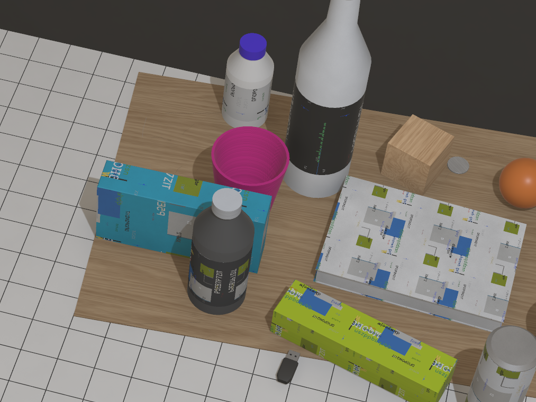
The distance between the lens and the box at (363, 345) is 1.68 m.
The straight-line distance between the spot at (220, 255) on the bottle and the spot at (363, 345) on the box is 0.17 m.
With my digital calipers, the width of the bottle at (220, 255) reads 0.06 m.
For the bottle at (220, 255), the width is 0.06 m.
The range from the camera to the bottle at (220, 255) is 1.64 m.
